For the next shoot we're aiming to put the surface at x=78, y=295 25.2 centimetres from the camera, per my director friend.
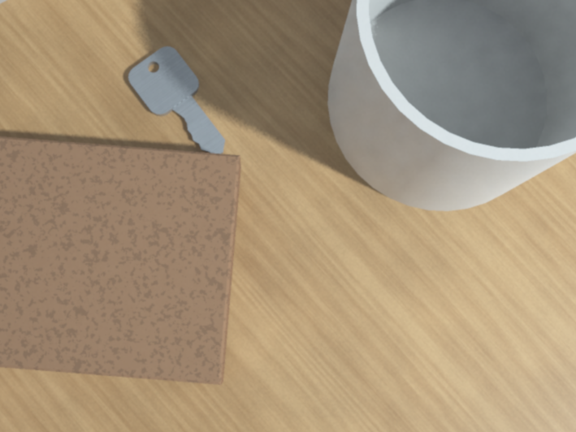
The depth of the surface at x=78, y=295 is 24.7 centimetres.
